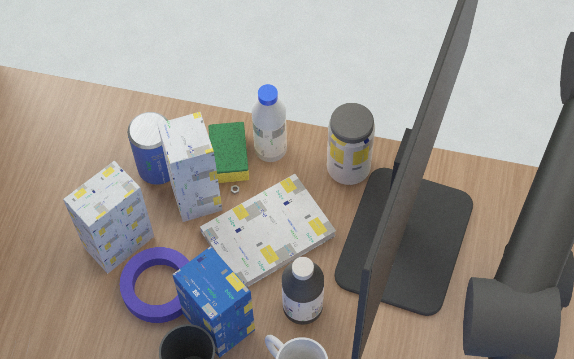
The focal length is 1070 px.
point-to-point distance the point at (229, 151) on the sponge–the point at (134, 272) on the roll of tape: 0.24m.
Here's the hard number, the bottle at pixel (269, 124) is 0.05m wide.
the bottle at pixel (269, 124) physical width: 0.05m.
